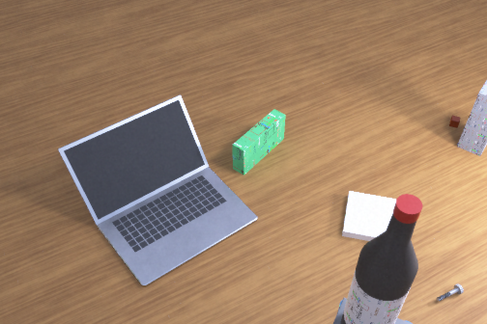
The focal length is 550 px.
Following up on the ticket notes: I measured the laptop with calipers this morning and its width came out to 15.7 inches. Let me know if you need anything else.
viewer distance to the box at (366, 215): 66.6 inches.
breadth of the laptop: 15.7 inches.
